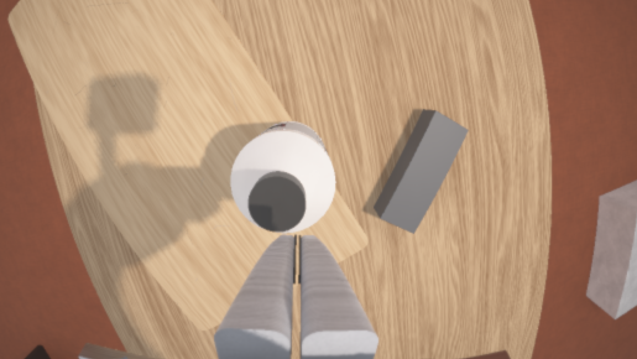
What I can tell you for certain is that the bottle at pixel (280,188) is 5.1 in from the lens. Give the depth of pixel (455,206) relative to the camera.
10 in
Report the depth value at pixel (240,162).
6.1 in
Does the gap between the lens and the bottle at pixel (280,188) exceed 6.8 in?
no
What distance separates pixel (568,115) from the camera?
31.5 in
